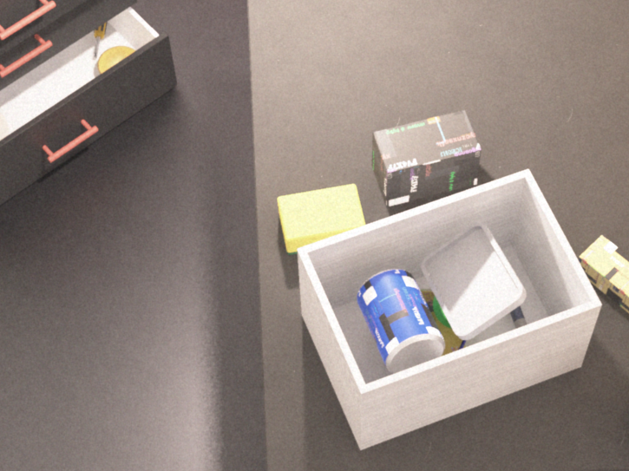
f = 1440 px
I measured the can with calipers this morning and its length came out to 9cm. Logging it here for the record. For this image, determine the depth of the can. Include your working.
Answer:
Actual span = 9.0 cm (from the question)
Edge pixels: (379, 273), (419, 364)
Span in pixels = √((419 − 379)² + (364 − 273)²) = 99 px
Distance from the camera = focal length × actual span / span in pixels = 1440 × 9.0 / 99 = 130.9 cm
